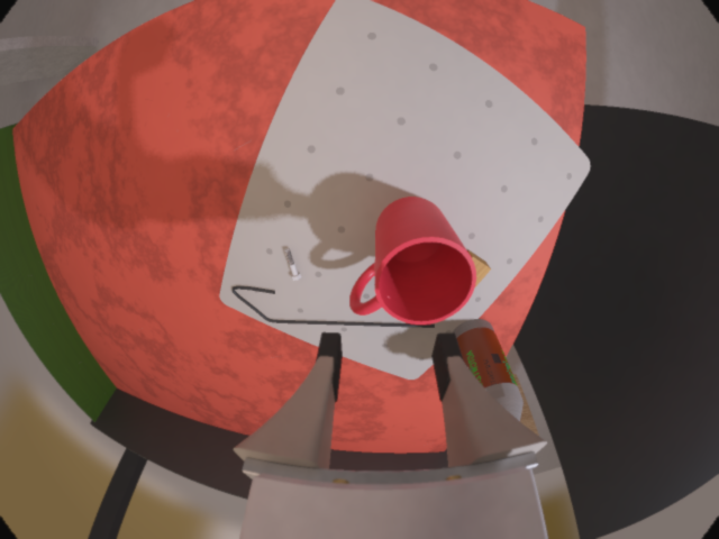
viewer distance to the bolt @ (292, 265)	267 mm
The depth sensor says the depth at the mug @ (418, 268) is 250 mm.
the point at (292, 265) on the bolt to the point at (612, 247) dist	641 mm
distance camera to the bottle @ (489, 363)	241 mm
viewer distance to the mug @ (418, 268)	250 mm
